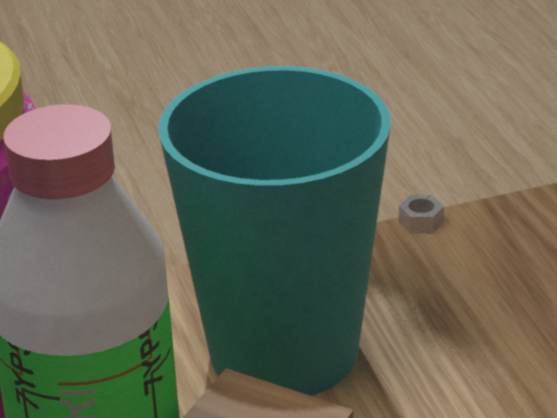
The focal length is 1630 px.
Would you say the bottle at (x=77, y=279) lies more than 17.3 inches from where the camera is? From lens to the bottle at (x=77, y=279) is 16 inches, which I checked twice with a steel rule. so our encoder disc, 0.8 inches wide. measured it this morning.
No.
